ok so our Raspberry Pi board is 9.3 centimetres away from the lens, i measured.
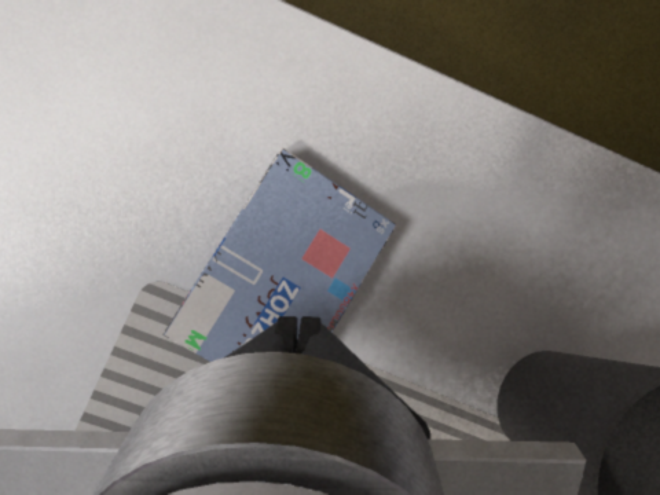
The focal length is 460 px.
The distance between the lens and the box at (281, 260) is 22.3 centimetres.
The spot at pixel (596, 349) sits 29.8 centimetres from the camera.
